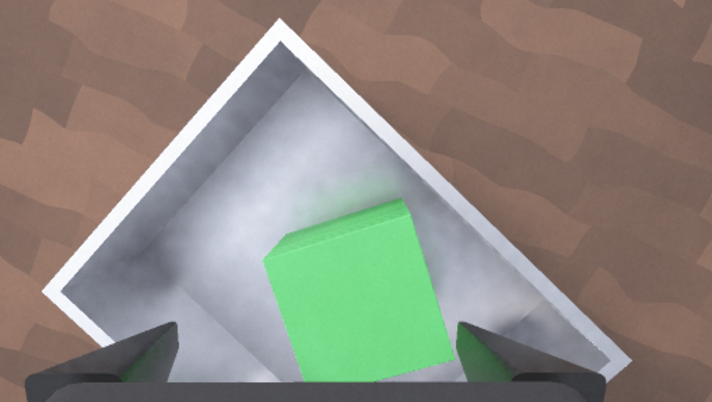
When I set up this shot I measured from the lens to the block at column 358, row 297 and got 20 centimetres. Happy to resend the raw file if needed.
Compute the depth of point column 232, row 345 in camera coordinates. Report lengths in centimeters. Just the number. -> 25.7
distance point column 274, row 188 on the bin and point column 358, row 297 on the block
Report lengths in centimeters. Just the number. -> 8.1
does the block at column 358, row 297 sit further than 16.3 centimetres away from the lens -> yep
